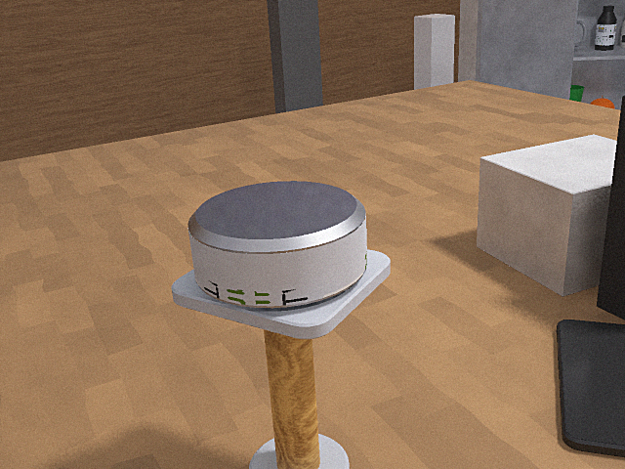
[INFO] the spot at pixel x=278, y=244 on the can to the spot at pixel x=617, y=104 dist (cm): 212.5
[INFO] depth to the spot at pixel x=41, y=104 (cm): 304.7
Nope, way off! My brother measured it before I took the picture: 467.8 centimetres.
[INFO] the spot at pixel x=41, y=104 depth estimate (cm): 467.8
